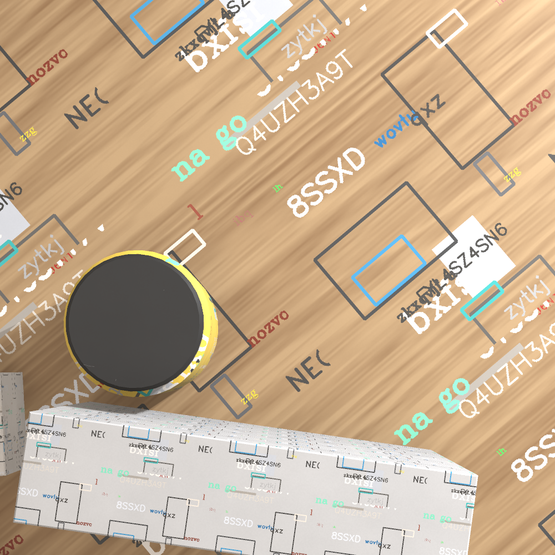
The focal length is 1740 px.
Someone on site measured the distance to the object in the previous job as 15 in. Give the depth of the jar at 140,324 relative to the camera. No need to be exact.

~39 in

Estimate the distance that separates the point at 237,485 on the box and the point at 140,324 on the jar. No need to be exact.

~6 in

